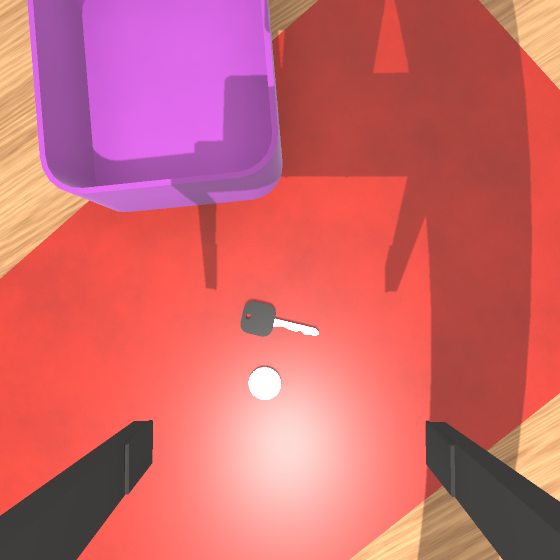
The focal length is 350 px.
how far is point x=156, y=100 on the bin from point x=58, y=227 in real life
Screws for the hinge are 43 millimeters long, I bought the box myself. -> 122 millimeters
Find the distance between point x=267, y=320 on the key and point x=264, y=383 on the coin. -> 47 millimeters
